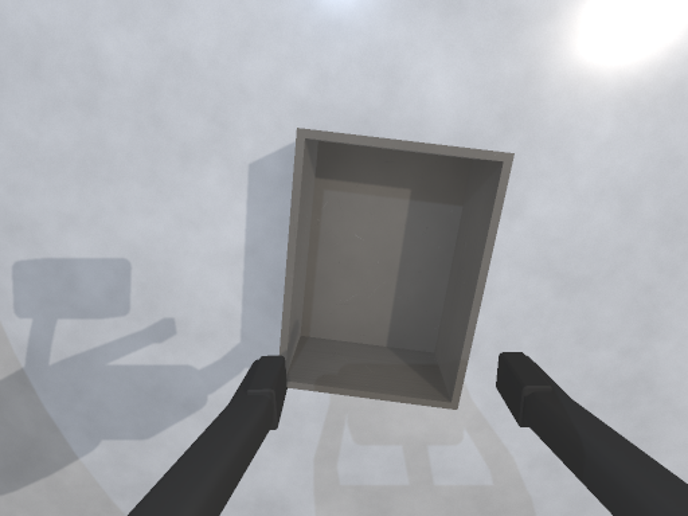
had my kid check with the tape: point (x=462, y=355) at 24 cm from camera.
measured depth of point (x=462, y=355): 24 cm
